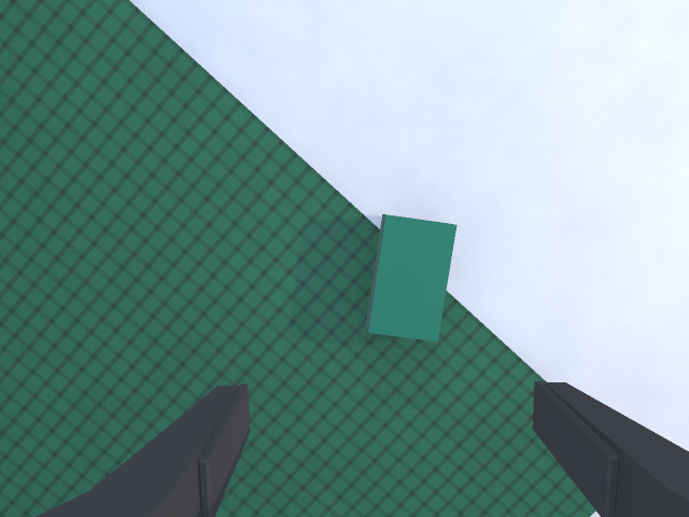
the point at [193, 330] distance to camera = 0.239 m
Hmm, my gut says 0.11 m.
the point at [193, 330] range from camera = 0.239 m
